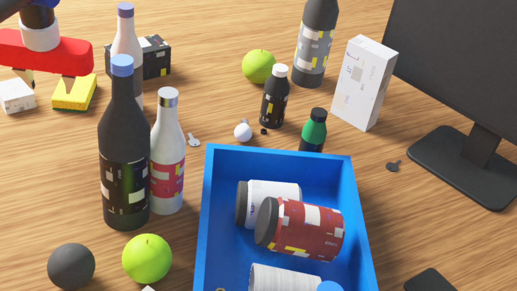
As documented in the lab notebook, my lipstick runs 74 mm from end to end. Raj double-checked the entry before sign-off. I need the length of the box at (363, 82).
186 mm.
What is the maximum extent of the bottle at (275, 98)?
140 mm.
